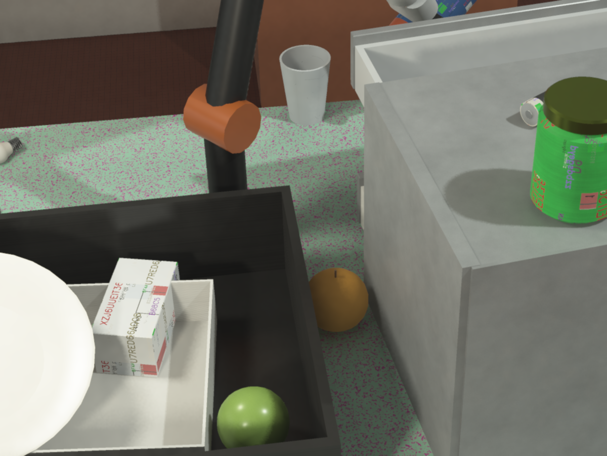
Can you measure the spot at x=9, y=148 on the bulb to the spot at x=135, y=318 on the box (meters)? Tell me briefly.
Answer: Around 0.457 m, point to point.
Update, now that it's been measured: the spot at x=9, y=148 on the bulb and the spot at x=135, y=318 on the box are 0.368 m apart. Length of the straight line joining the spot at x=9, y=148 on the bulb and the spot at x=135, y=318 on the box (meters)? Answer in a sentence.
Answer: I get 0.368 m.
